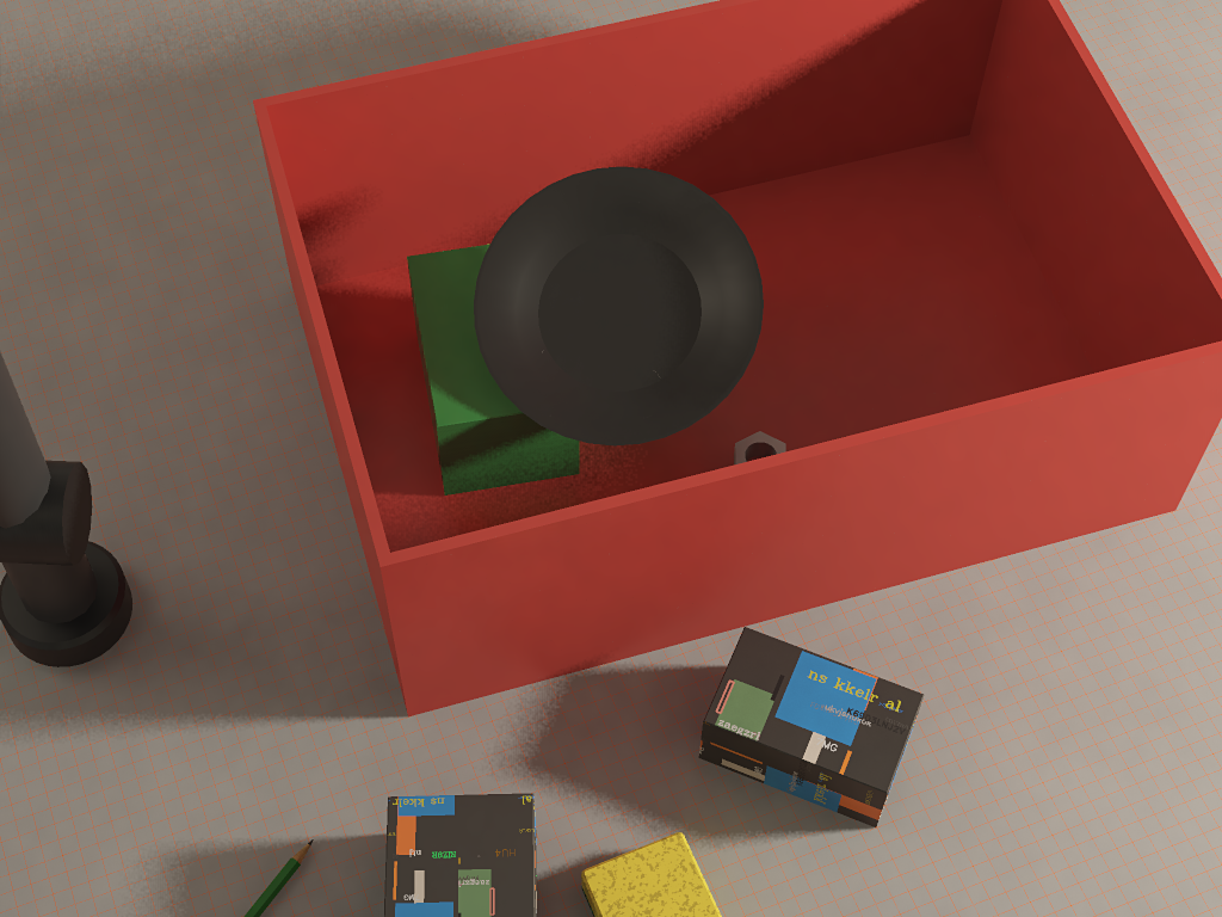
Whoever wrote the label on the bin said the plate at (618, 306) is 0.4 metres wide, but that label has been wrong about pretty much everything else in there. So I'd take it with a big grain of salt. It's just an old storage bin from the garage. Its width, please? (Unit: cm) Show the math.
Depth ≈ 141.4 cm
Opposite edges: (474, 305), (763, 305)
Size in pixels = 763 − 474 = 289 px
Focal length ≈ 1960 px
Real size = depth × size in pixels ÷ focal length = 141.4 × 289 ÷ 1960 = 20.8 cm
